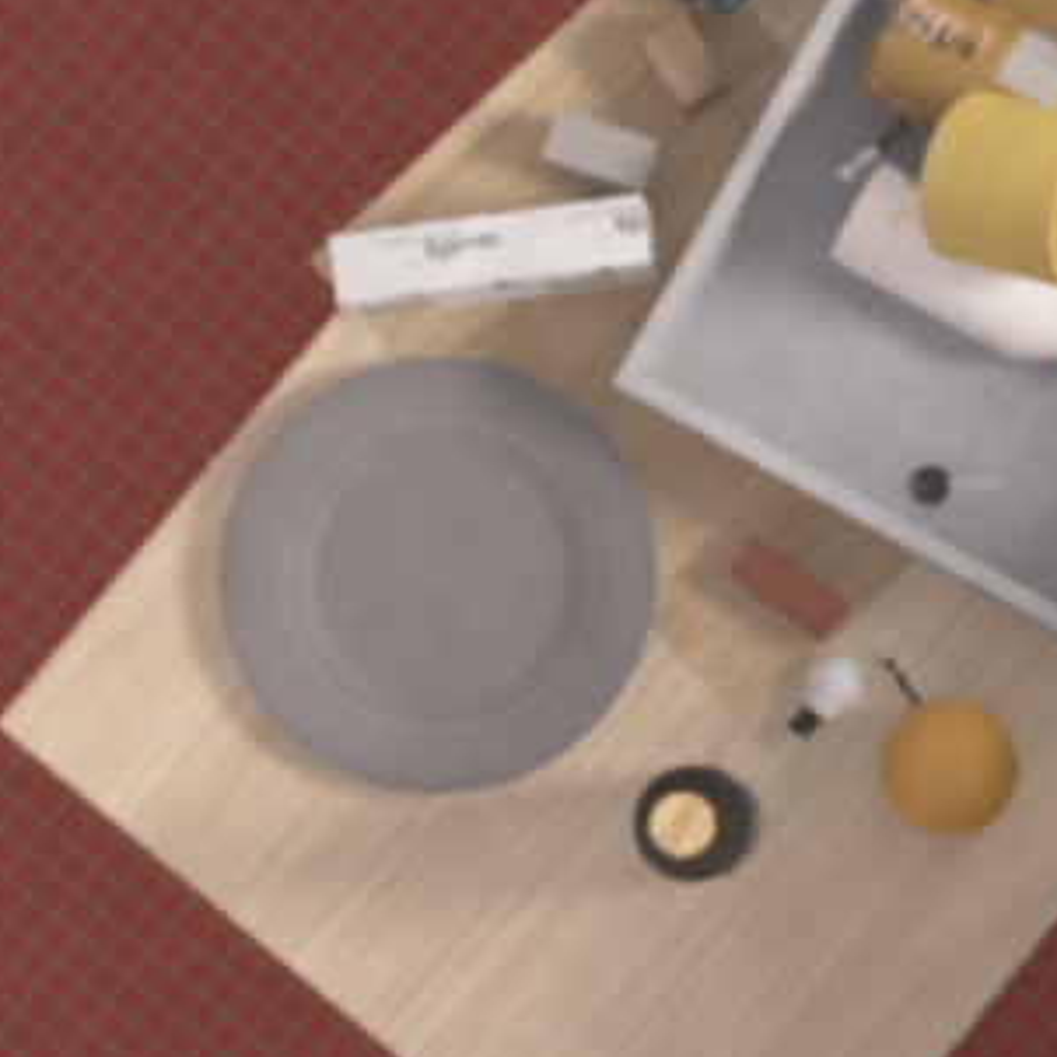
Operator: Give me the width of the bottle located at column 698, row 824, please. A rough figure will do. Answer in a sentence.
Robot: It's about 7 cm across.
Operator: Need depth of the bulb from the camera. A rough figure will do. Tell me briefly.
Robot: Estimated at 255 cm.
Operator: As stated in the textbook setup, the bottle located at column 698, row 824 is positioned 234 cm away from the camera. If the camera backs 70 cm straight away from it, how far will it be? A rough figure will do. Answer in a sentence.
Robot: That comes to 304 cm.
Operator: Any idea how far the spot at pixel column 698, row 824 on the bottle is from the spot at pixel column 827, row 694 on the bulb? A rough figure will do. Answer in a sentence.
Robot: I get 22 cm.
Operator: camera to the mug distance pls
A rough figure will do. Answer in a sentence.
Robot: That's 243 cm.
